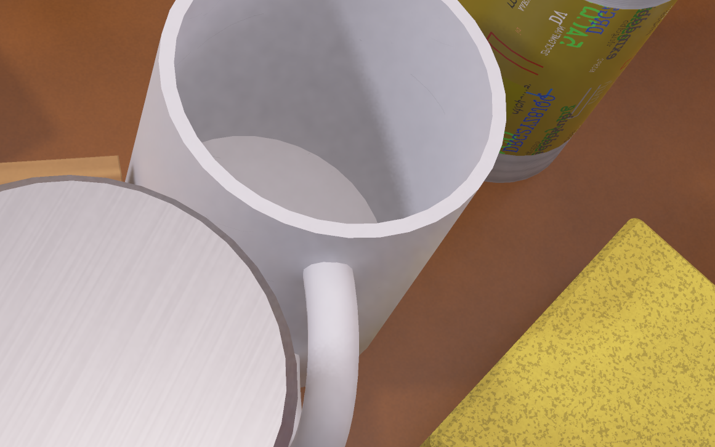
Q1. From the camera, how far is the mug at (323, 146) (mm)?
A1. ~361 mm

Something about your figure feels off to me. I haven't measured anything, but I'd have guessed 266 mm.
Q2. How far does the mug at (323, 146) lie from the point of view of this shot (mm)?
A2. ~361 mm

